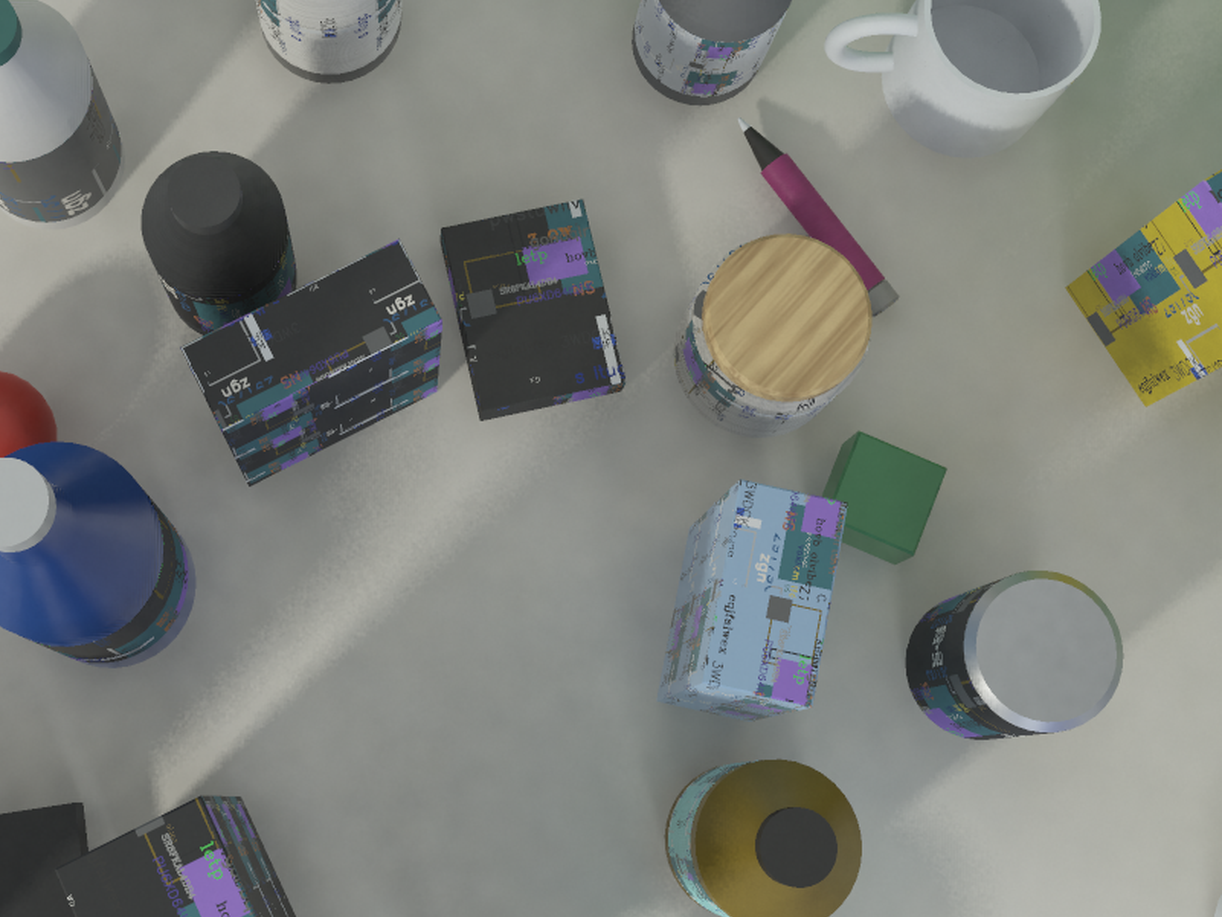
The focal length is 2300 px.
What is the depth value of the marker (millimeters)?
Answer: 1095
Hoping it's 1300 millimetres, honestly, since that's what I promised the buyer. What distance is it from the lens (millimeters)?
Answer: 1095
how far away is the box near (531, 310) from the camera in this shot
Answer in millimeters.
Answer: 1068
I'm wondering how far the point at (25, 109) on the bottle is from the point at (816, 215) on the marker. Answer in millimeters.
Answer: 380
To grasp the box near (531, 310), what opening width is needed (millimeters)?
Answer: 69
